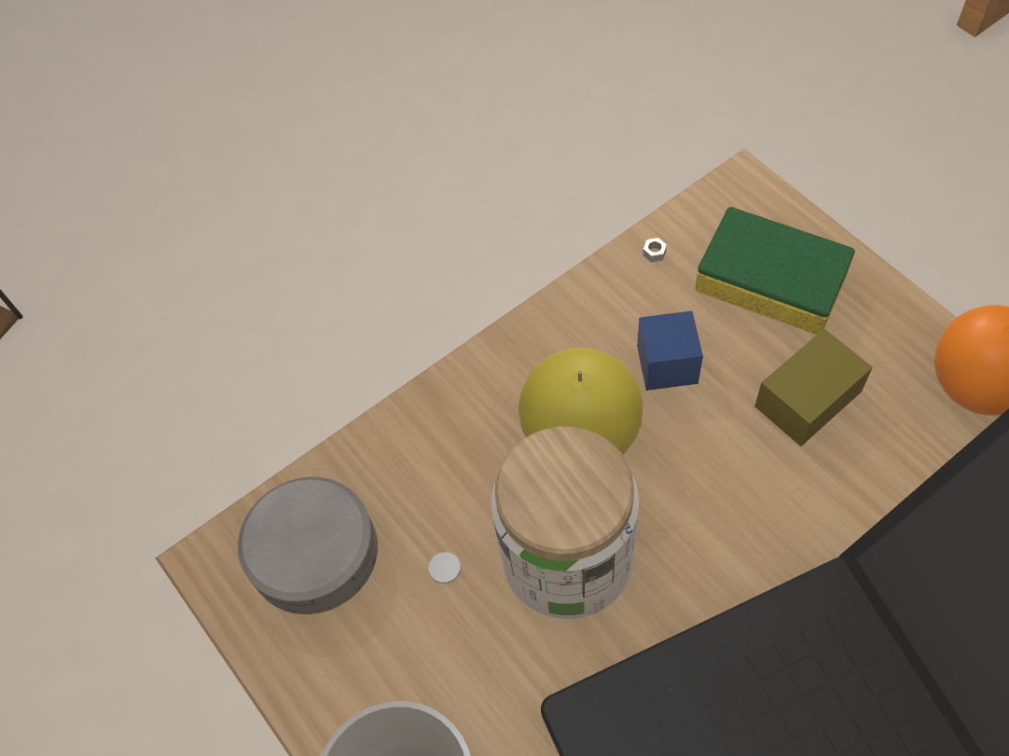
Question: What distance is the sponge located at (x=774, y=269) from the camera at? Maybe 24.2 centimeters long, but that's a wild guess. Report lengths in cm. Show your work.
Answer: Real size ≈ 10.0 cm
Edges: (708, 245), (838, 292)
Apparent size = √((838 - 708)² + (292 - 245)²) = 138 px
Focal length ≈ 1050 px
Distance from the camera = focal length × real size / apparent size = 1050 × 10.0 / 138 = 76.1 cm
